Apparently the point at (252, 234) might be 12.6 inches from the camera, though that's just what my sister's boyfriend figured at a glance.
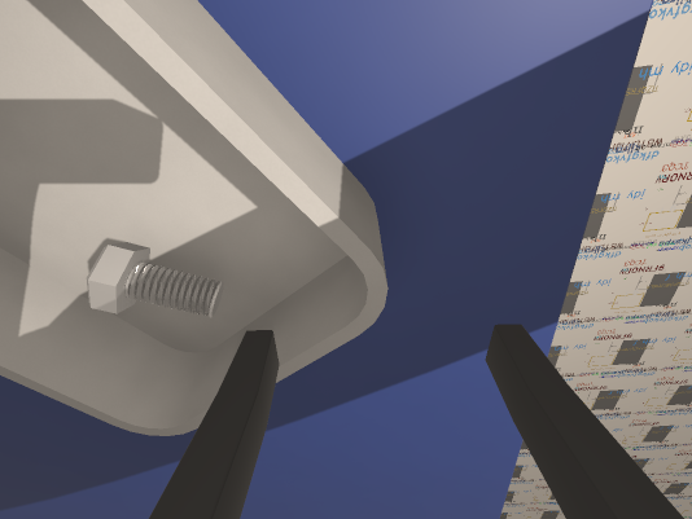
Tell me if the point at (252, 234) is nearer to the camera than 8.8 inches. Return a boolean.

True

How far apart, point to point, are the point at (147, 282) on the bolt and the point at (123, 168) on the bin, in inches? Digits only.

2.1

